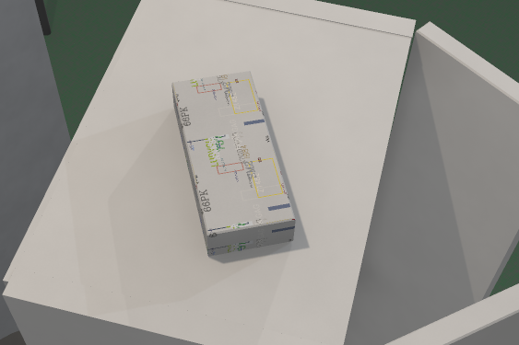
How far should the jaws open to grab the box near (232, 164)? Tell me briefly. The span of the box near (232, 164) from edge to edge is 1.9 inches.
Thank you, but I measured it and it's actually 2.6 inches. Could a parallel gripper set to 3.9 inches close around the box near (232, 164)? Yep
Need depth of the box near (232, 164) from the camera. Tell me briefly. The range from the camera to the box near (232, 164) is 24.8 inches.
